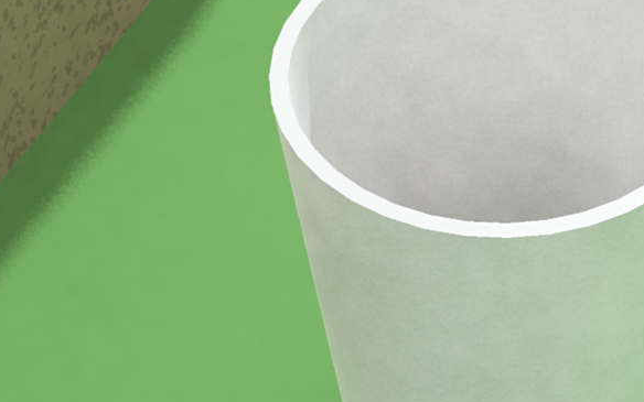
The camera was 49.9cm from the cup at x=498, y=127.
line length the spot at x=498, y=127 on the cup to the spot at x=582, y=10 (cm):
3.3
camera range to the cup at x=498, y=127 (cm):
49.9
